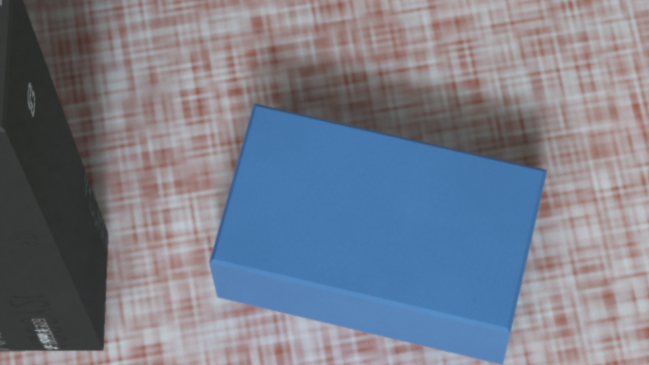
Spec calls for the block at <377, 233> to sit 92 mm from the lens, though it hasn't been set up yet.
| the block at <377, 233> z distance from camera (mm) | 613 |
